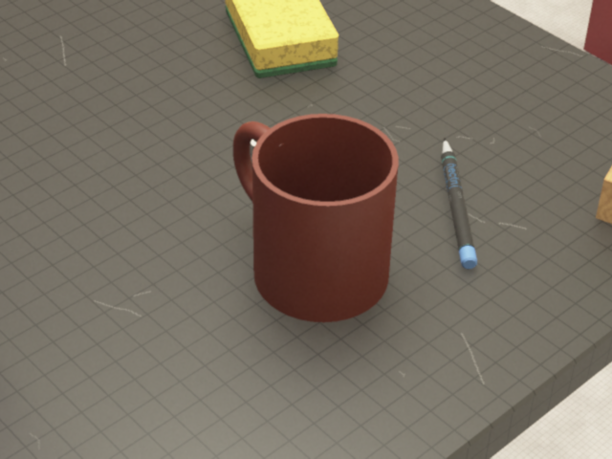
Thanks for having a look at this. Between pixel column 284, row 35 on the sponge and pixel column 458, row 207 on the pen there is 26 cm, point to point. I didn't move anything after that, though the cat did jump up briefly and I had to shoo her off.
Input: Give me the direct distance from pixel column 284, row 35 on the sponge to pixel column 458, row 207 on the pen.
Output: 26 cm
